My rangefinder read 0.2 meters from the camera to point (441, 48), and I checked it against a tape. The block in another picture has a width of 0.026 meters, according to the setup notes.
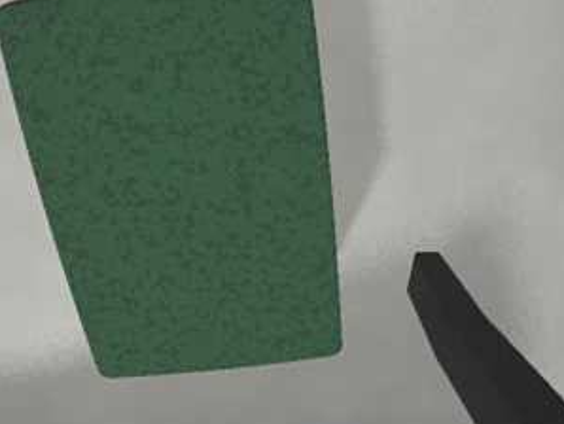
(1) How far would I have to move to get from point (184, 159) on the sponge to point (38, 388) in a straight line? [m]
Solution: 0.164
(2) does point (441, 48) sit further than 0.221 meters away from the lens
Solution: No
